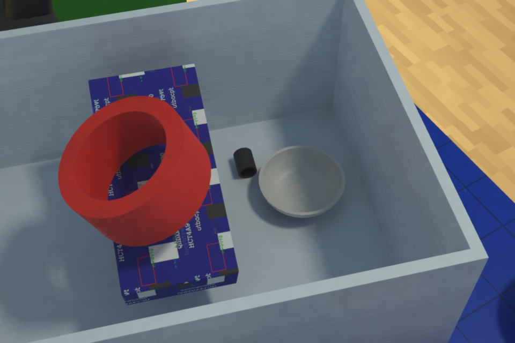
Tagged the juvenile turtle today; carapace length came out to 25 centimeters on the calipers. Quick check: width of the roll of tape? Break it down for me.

Depth ≈ 52.3 cm
Edges: (80, 216), (189, 129)
Size in pixels = √((189 − 80)² + (216 − 129)²) = 139 px
Focal length ≈ 730 px
Actual size = depth × size in pixels ÷ focal length = 52.3 × 139 ÷ 730 = 10.0 cm
